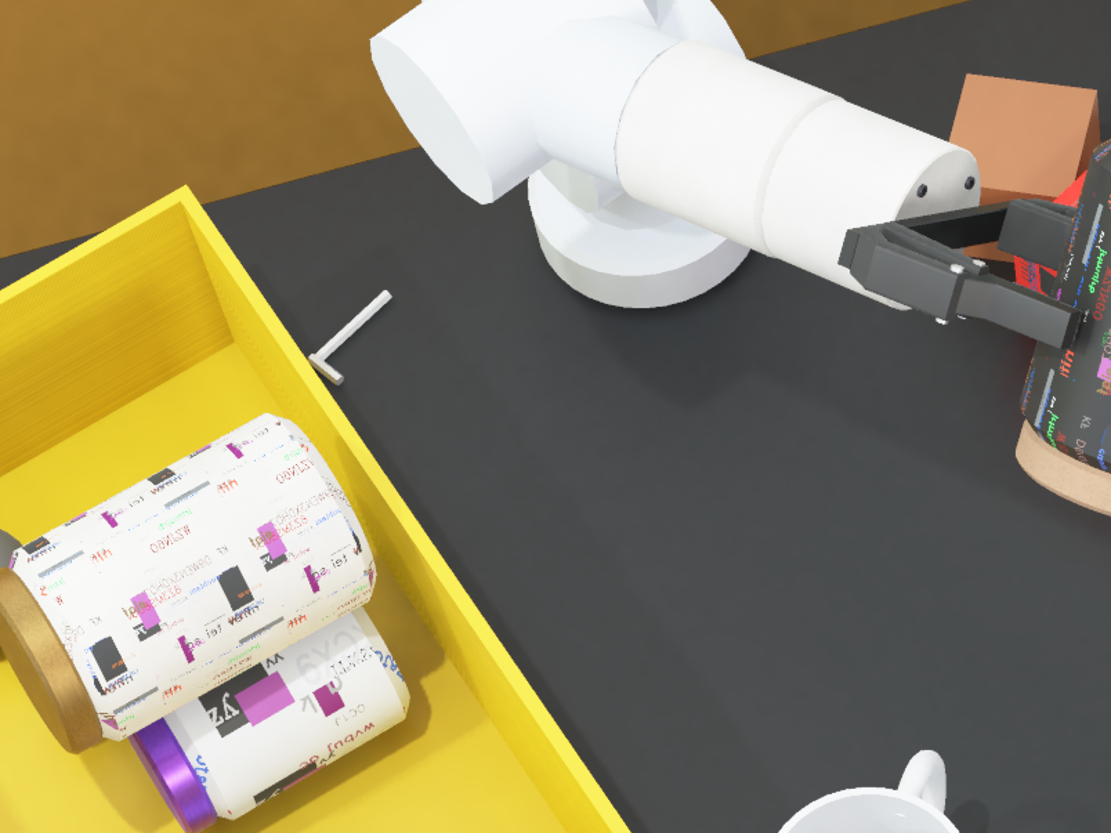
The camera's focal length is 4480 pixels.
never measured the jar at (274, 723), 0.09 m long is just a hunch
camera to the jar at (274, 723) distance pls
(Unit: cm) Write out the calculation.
Physical size: about 11.2 cm
Endpoints: (160, 789), (392, 659)
Size in the image = sqrt((392 - 160)^2 + (789 - 659)^2) = 266 px
Depth = focal length * physical size / size in the image = 4480 * 11.2 / 266 = 188.6 cm
